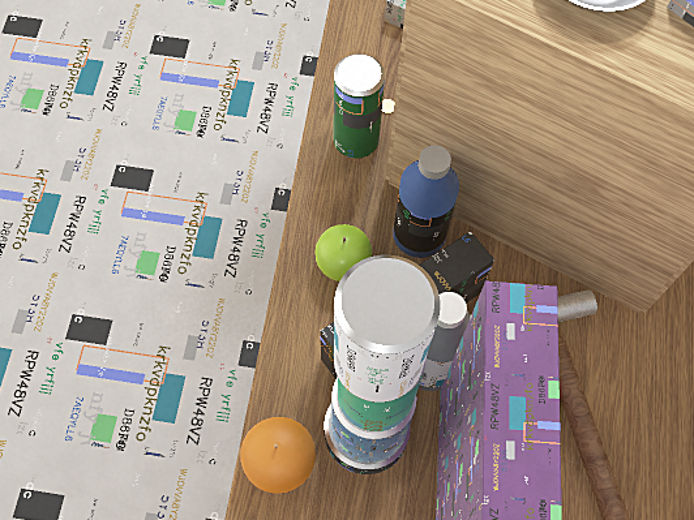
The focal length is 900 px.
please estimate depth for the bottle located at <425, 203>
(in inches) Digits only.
34.9
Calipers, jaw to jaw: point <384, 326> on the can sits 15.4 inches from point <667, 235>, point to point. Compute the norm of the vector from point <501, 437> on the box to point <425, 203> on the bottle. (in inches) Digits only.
12.7
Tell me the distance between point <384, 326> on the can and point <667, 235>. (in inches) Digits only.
15.4
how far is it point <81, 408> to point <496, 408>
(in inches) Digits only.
51.5
